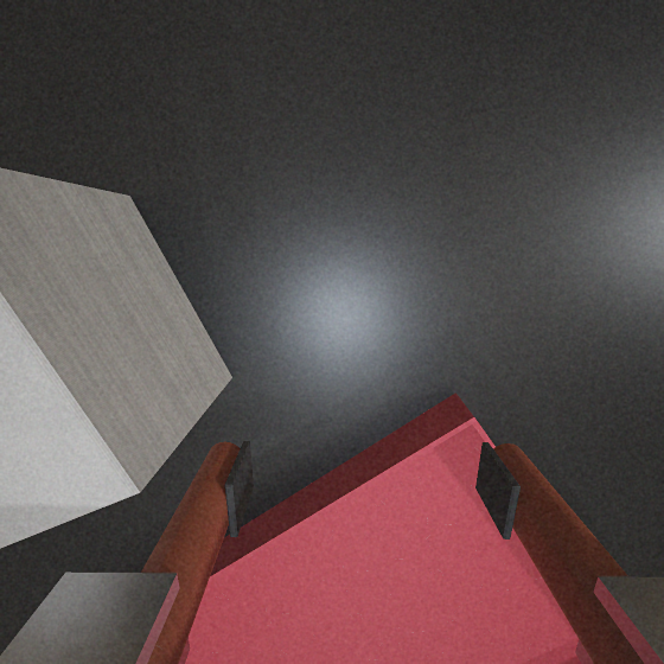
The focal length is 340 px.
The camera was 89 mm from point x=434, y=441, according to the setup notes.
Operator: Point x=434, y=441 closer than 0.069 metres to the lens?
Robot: no
